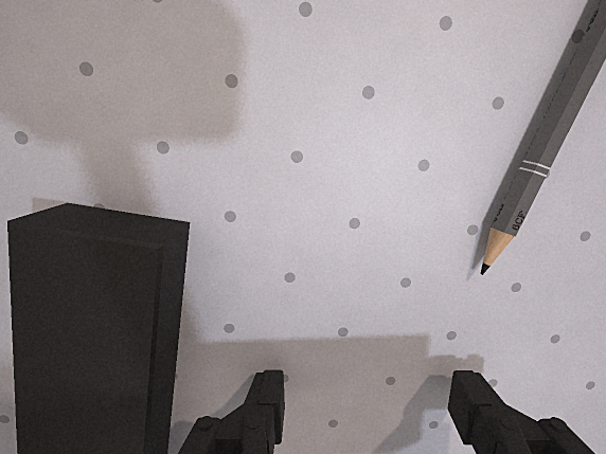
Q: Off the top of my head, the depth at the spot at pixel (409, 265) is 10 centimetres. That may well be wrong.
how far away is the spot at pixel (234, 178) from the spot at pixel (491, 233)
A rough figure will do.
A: roughly 9 centimetres
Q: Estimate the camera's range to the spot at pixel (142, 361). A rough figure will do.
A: roughly 10 centimetres
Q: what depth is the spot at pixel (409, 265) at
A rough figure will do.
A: roughly 13 centimetres
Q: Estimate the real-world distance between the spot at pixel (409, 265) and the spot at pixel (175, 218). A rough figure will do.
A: roughly 9 centimetres
